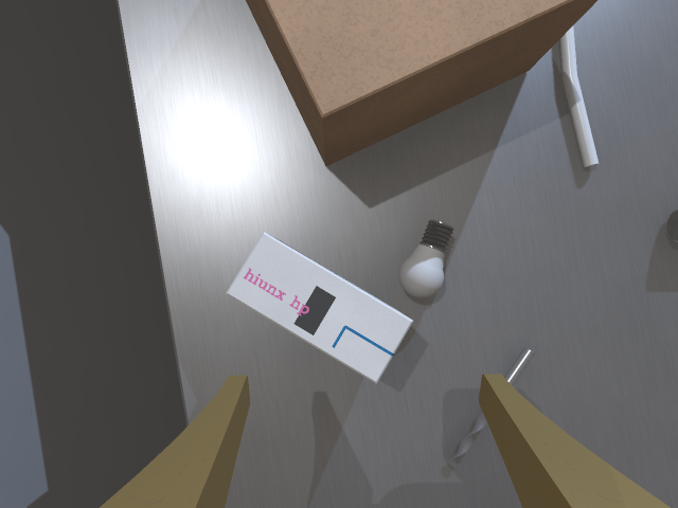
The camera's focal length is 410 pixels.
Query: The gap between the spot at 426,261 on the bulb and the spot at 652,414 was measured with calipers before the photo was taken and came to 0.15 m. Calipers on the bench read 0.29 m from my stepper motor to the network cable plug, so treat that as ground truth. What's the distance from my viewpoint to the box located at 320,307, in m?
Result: 0.16 m
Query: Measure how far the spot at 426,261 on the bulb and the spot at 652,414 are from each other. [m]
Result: 0.15 m
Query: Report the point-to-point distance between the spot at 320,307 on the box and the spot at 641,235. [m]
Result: 0.18 m
